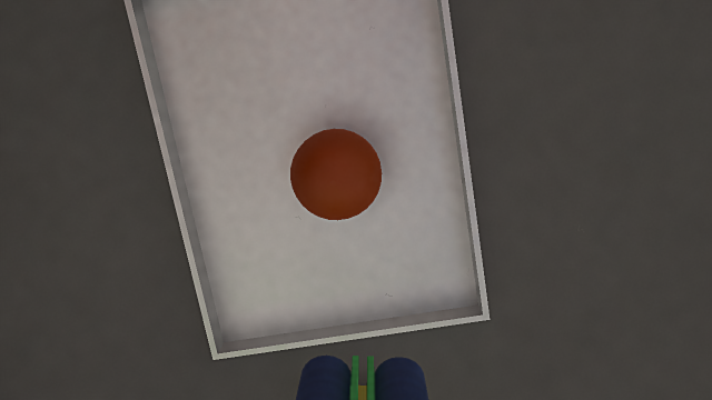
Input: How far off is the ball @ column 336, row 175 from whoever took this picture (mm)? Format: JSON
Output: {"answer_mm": 221}
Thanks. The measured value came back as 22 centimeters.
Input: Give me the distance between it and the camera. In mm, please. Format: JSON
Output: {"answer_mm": 220}
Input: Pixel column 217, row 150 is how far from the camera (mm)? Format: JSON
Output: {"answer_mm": 259}
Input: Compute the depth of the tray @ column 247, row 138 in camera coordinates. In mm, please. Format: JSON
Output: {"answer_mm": 258}
